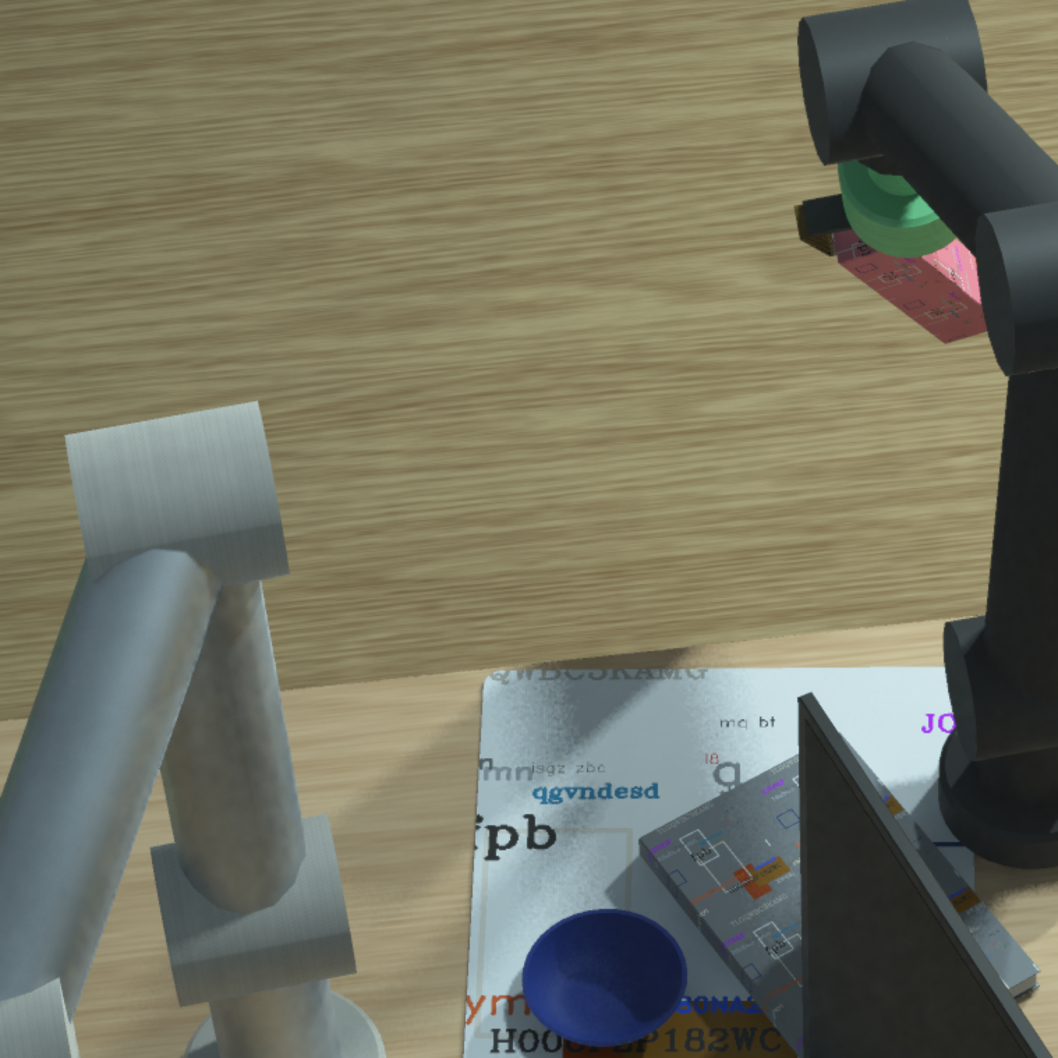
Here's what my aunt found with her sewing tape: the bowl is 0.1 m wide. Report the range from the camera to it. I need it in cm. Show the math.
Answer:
Actual span = 10.0 cm (your figure)
Opposite edges: (522, 977), (686, 977)
Span in the image = 686 - 522 = 164 px
Focal length ≈ 4370 px
Depth = focal length * actual span / span in the image = 4370 * 10.0 / 164 = 266.5 cm
